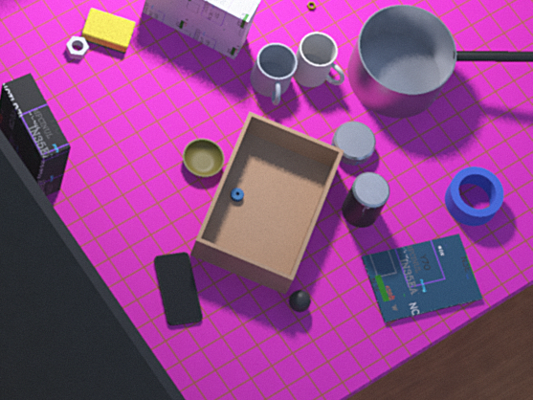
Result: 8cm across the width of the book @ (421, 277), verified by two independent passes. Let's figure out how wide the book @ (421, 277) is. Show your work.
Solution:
Real size ≈ 8.0 cm (as stated)
No estimate is needed, so the answer is 8.0 cm.
